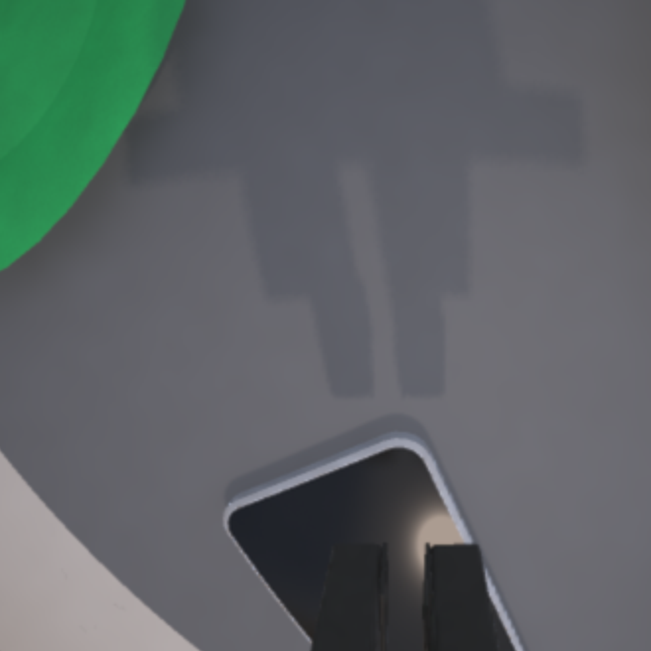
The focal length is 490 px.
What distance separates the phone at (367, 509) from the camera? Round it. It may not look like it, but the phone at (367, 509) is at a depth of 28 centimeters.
28 centimeters

